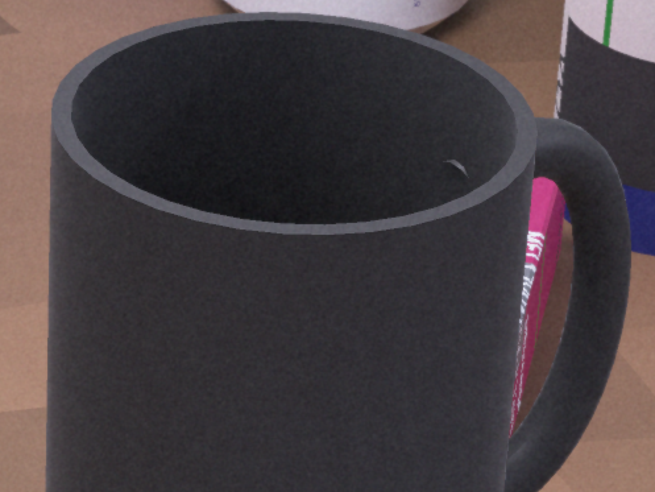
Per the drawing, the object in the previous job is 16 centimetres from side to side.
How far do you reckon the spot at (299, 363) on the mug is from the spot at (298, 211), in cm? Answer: 7.2 centimetres.
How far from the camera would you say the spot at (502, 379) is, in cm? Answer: 51.4 centimetres.
